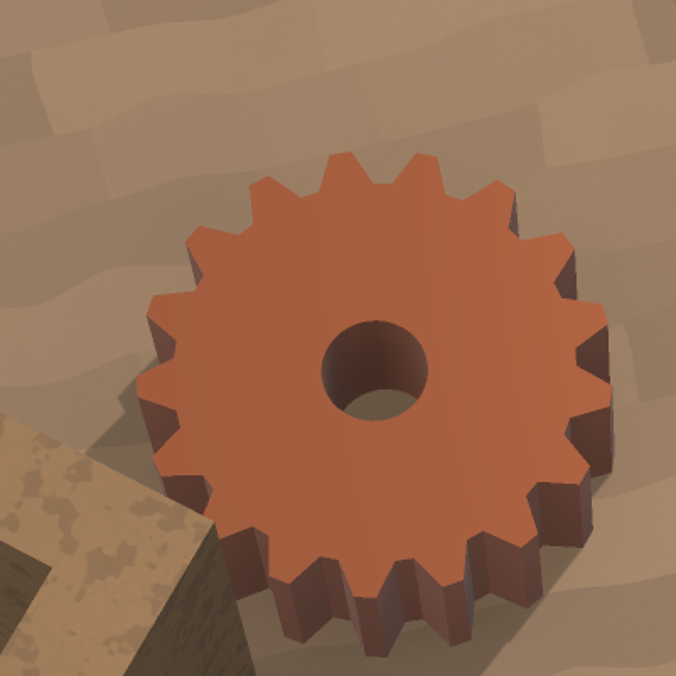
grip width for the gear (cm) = 5.7
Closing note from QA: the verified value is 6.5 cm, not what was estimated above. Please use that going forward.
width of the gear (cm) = 6.5
